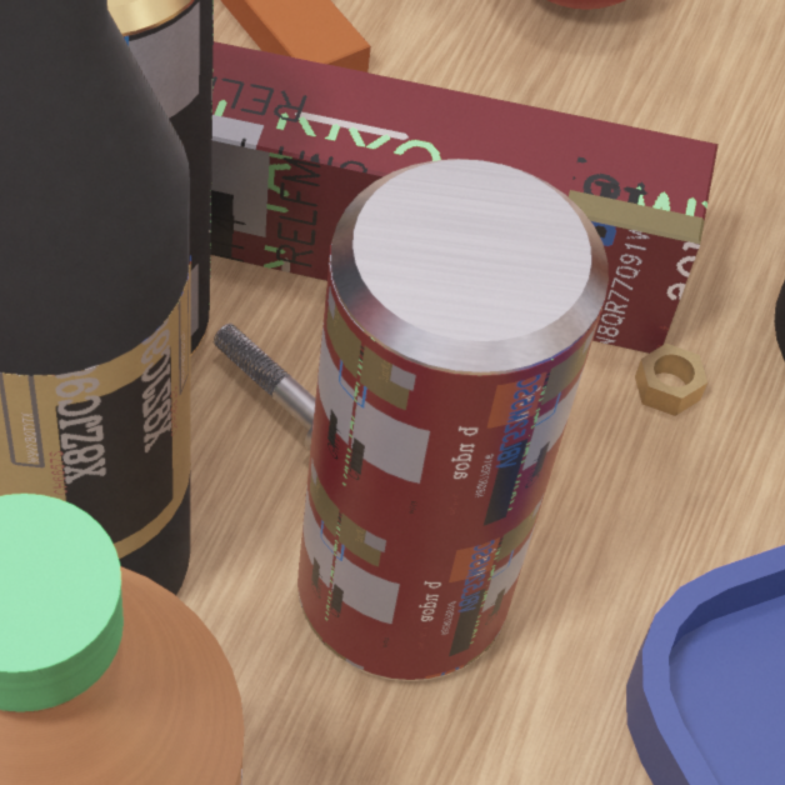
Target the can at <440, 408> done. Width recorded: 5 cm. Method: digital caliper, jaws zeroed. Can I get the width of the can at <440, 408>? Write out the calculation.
True size: about 5.0 cm (from the question)
Answer: 5.0 cm
